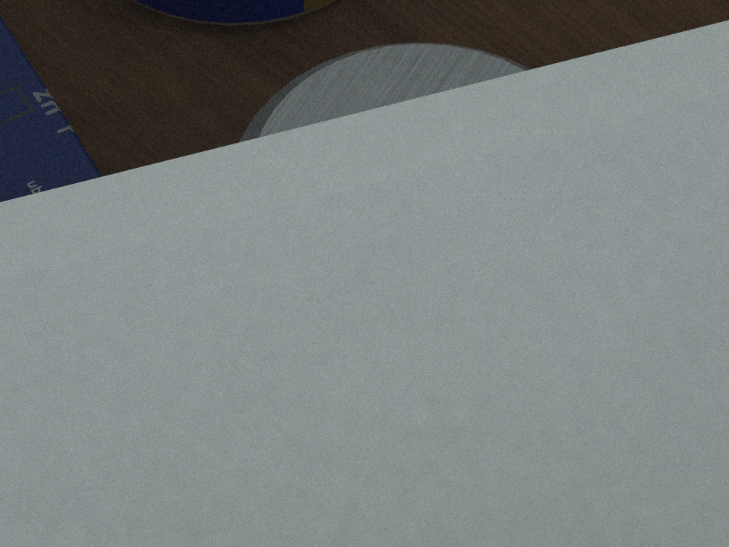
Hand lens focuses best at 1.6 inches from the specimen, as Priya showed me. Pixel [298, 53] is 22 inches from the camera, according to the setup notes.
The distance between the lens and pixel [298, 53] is 22 inches.
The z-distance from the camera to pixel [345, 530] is 12.5 inches.
